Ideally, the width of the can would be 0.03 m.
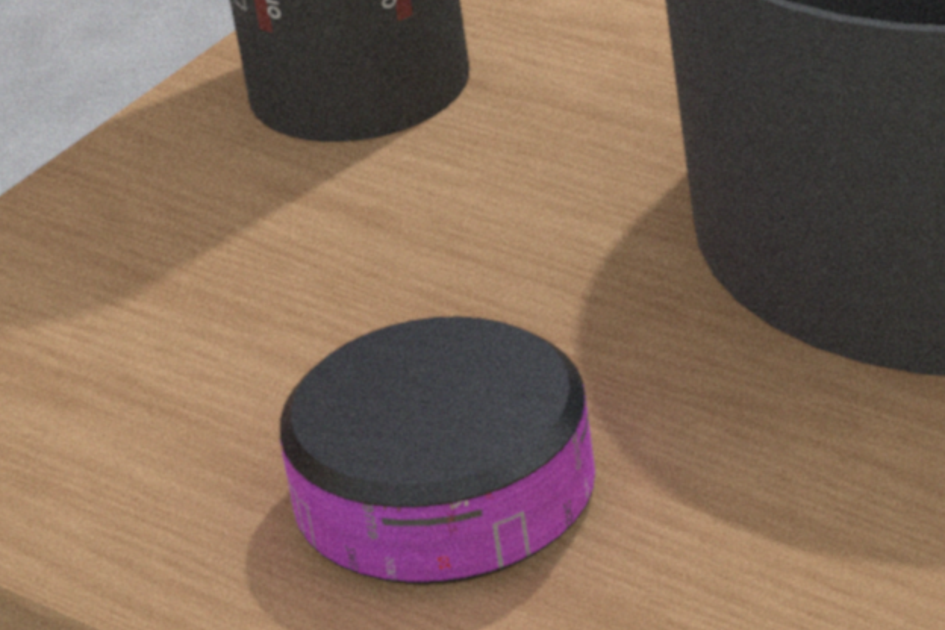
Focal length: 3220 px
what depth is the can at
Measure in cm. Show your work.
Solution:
Physical size ≈ 8.3 cm
Edges: (287, 475), (587, 425)
Size in pixels = √((587 - 287)² + (475 - 425)²) = 304 px
Distance = focal length × physical size / size in pixels = 3220 × 8.3 / 304 = 87.9 cm
